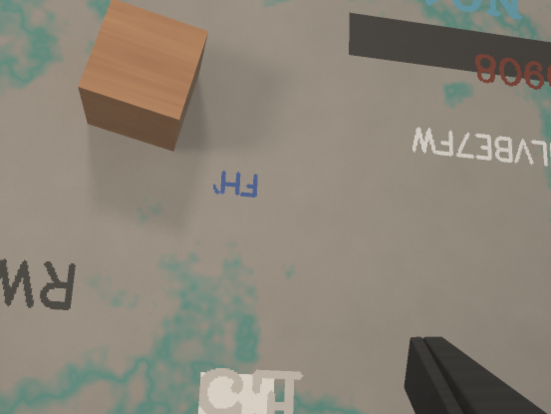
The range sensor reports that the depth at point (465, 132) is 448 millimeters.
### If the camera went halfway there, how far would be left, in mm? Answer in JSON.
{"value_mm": 224}

